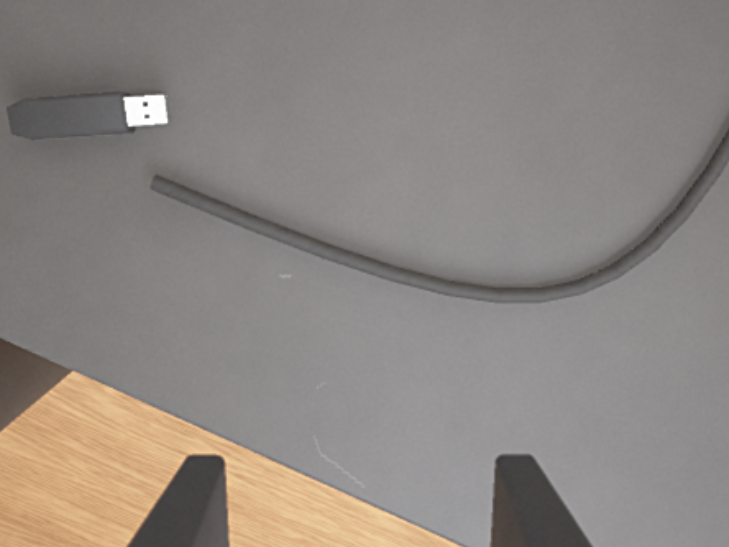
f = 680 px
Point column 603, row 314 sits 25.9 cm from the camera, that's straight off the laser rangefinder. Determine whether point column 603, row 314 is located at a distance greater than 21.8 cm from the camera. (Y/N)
Y.

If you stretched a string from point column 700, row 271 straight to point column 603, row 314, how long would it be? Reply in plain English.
Straight line: 4 cm.

